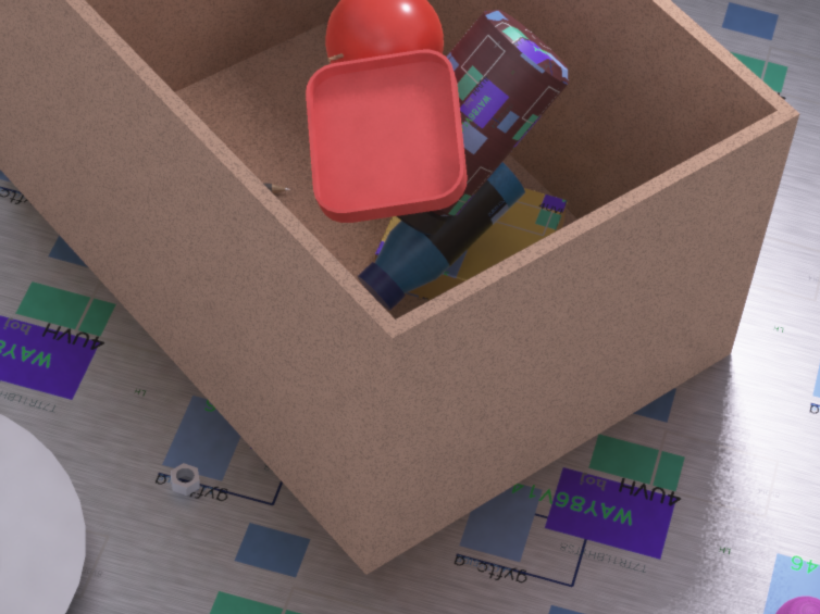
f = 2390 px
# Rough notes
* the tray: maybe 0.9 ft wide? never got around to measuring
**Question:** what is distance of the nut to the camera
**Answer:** around 4.7 ft

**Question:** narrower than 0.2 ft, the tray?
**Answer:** no

